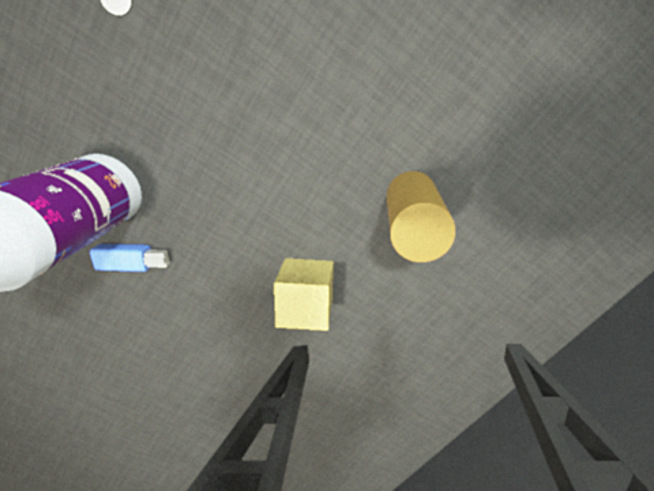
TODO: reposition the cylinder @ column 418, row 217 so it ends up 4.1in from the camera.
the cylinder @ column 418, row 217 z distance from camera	8.5in
